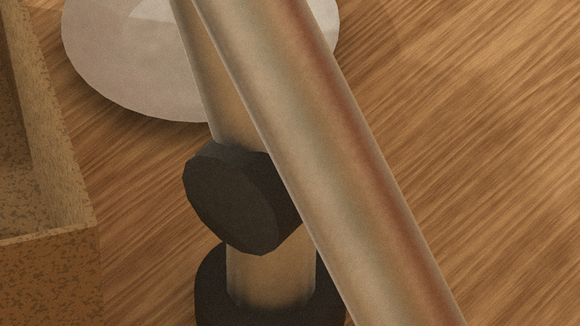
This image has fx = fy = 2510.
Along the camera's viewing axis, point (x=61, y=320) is 1.65m out.
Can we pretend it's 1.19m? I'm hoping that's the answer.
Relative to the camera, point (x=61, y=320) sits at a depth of 1.65m.
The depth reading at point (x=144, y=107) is 1.88m.
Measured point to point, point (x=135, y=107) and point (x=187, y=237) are 0.12m apart.
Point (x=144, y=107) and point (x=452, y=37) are 0.26m apart.
